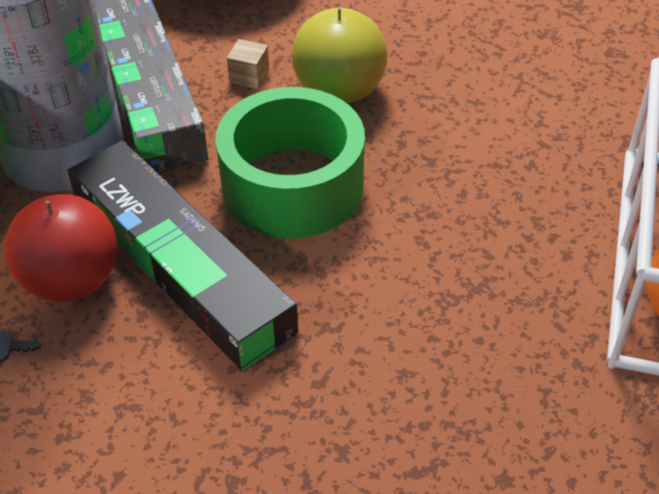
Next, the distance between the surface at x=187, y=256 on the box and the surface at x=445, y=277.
166 mm
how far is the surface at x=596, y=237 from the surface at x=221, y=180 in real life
255 mm
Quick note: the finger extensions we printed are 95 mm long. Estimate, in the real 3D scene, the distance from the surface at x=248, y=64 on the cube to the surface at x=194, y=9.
114 mm
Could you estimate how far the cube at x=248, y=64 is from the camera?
781 mm
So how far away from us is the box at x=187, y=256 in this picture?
644 mm
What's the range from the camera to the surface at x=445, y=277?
671 mm
